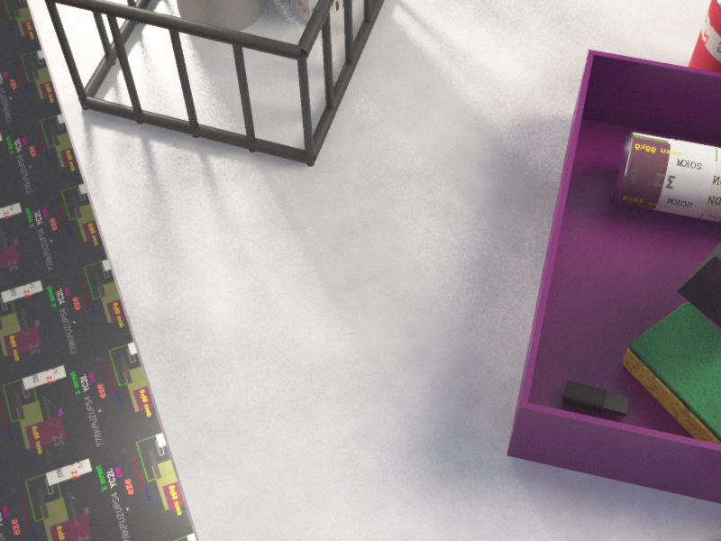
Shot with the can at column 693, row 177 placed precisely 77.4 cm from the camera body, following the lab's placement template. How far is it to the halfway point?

38.7 cm

